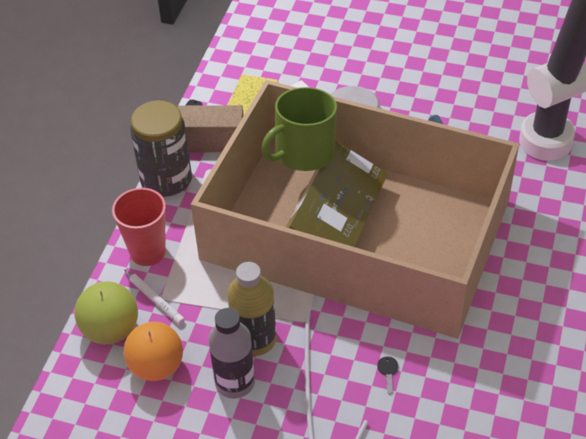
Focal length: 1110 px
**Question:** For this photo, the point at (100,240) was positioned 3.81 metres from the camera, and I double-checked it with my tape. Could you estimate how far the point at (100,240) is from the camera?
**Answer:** 3.81 metres

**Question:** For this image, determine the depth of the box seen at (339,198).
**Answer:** 2.16 metres

